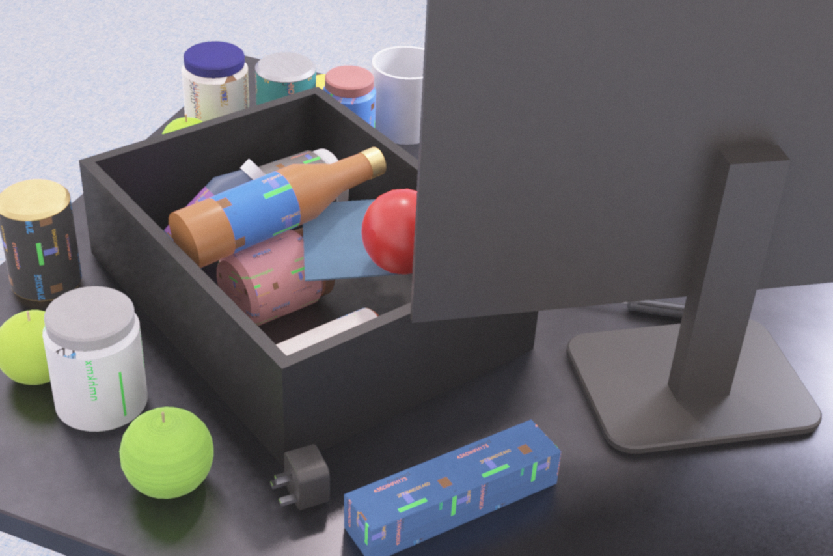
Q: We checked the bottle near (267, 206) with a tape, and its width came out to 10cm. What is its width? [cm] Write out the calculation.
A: Physical span = 10.0 cm, as given
There's nothing to calculate: the width is 10.0 cm.
